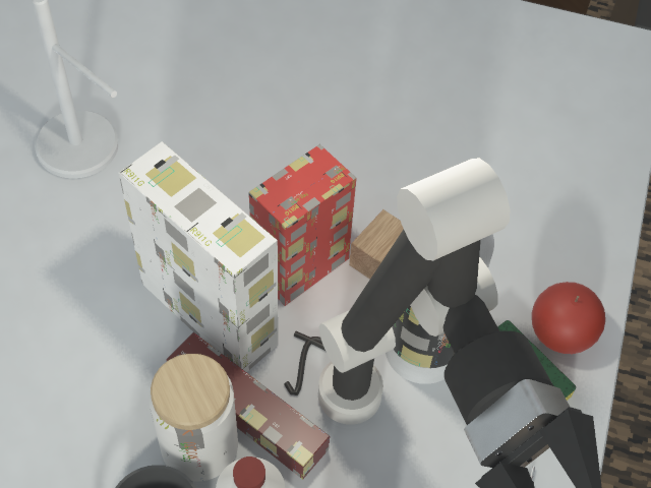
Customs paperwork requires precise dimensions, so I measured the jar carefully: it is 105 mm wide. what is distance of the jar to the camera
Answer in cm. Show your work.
True span ~ 10.5 cm (given)
Opposite edges: (154, 421), (235, 412)
Span in the image = sqrt((235 - 154)**2 + (421 - 412)**2) = 81 px
Focal length ~ 1080 px
Distance from the camera = focal length * true span / span in the image = 1080 * 10.5 / 81 = 140.0 cm
